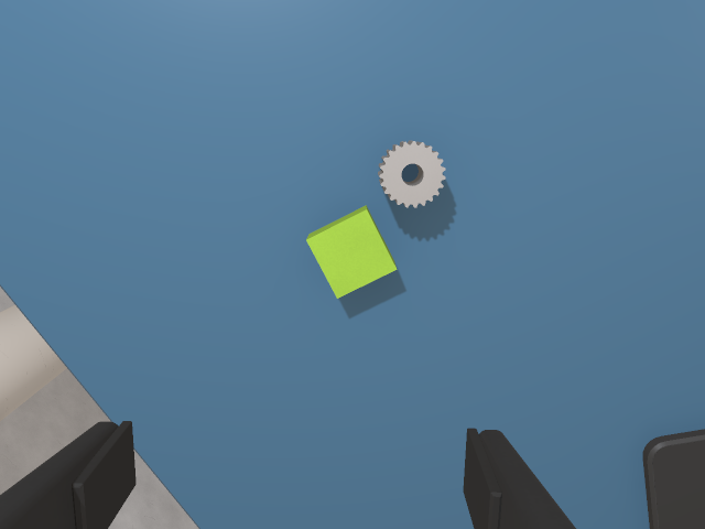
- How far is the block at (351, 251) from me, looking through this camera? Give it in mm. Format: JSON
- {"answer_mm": 265}
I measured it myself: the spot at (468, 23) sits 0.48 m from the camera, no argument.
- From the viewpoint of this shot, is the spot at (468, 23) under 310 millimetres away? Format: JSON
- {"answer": false}
